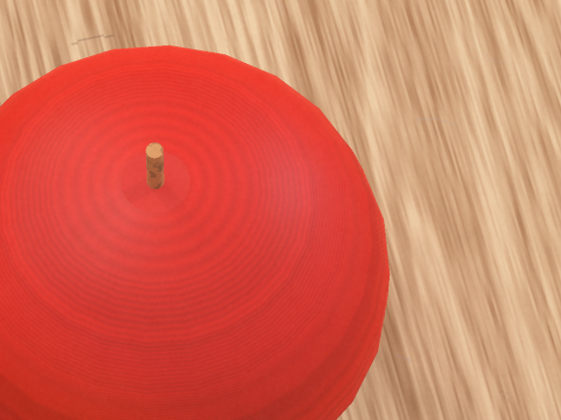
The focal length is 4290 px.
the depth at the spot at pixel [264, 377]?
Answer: 62.7 cm
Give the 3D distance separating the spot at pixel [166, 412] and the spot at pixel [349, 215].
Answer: 4.1 cm
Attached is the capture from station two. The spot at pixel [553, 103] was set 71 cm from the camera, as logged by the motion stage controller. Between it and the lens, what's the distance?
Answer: 71 cm
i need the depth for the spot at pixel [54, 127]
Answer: 63.8 cm
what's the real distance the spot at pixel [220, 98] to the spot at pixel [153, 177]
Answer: 2.1 cm
